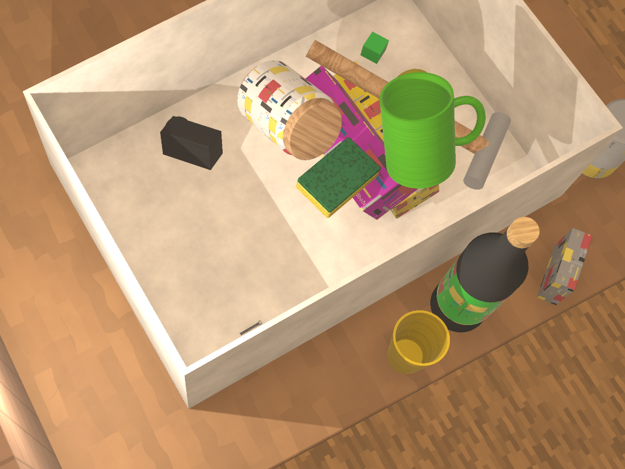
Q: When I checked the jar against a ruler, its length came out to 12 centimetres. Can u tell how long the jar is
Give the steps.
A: Actual span = 12.0 cm (from the question)
So the length is 12.0 cm.
